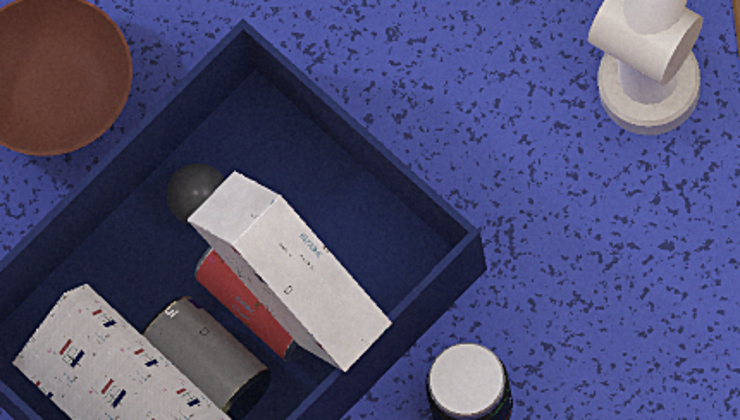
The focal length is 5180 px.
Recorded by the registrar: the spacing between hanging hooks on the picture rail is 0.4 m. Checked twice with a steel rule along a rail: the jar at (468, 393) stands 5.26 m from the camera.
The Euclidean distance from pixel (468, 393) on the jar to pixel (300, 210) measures 0.31 m.
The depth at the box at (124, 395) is 5.29 m.
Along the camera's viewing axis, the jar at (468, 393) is 5.26 m out.
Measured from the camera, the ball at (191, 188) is 5.39 m away.
